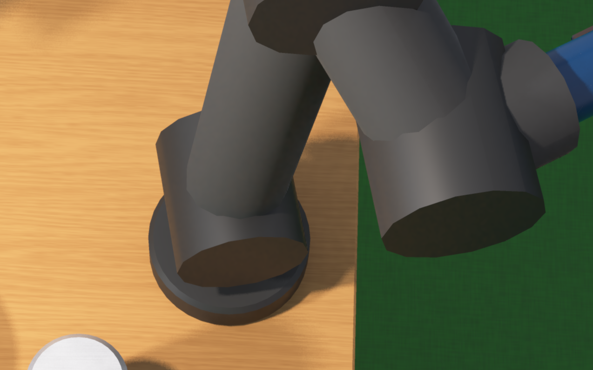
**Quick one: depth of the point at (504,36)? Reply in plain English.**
Seen from the camera, the point at (504,36) lies at a depth of 246.5cm.

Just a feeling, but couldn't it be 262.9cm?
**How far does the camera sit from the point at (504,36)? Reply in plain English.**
The depth of the point at (504,36) is 246.5cm.

